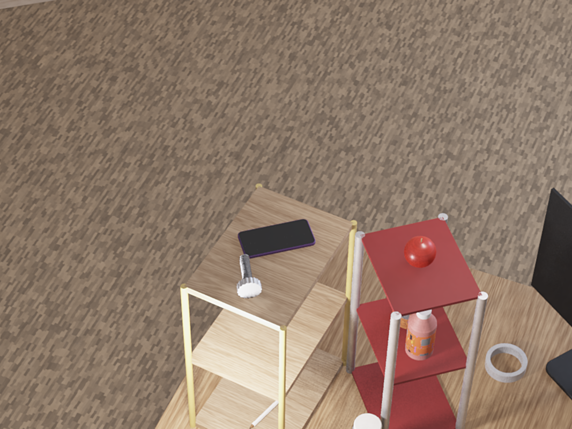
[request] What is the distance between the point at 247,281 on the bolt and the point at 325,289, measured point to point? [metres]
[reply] 0.39 m
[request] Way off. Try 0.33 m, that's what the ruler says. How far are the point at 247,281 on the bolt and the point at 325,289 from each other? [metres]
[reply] 0.33 m
